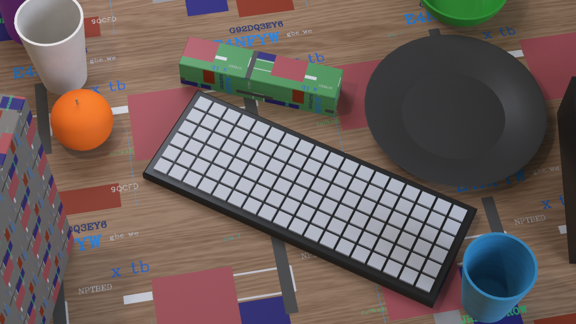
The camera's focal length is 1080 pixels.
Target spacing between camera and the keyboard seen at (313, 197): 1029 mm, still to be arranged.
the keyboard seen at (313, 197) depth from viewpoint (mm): 1216
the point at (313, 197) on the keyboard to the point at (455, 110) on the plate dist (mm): 214
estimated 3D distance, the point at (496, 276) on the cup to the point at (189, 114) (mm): 396
